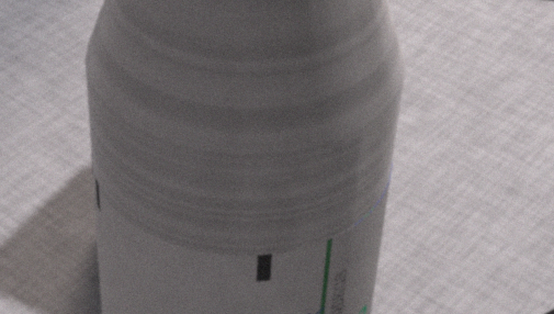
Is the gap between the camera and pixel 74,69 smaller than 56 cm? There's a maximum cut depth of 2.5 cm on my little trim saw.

yep

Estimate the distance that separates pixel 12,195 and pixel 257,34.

22.2 cm

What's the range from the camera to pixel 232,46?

20 cm

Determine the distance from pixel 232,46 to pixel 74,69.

26.8 cm

